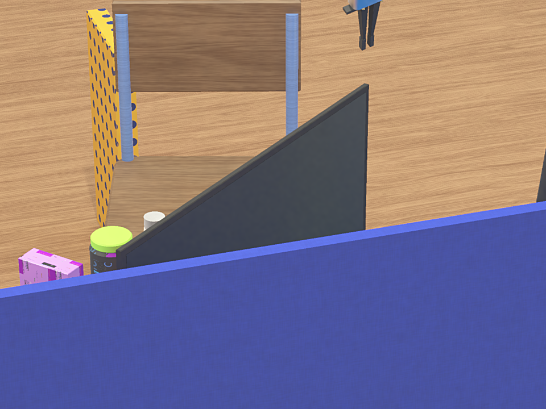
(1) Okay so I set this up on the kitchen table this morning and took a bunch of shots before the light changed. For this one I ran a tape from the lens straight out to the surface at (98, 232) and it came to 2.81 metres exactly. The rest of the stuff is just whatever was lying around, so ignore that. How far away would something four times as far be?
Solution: 11.24 metres.
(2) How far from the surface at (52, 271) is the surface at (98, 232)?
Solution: ~0.23 metres.
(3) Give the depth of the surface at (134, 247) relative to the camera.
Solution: ~2.06 metres.
